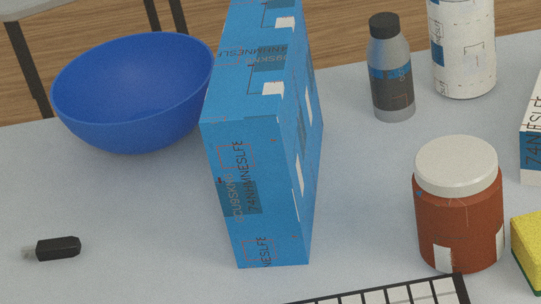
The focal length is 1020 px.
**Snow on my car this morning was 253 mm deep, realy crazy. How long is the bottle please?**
That's around 113 mm.

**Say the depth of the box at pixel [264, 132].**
Estimated at 804 mm.

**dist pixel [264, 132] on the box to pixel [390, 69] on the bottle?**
234 mm

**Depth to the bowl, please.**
It's about 1121 mm away.

